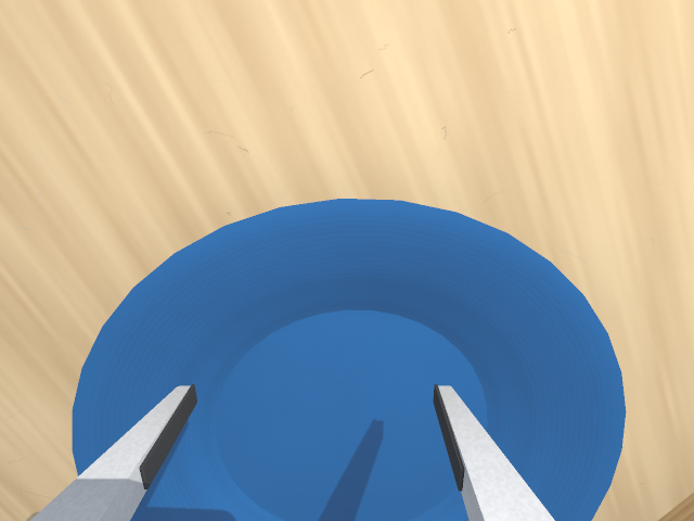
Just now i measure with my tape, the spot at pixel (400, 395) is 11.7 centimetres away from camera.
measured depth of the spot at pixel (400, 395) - 11.7 centimetres
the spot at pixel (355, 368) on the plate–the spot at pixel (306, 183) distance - 5.4 centimetres
